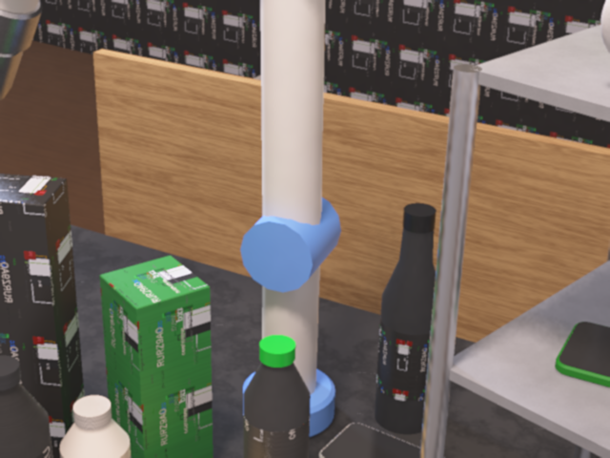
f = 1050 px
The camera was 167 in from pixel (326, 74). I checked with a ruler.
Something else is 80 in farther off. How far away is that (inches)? 247 in
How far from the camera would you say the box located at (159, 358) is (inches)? ~35 in
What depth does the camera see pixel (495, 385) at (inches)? ~28 in
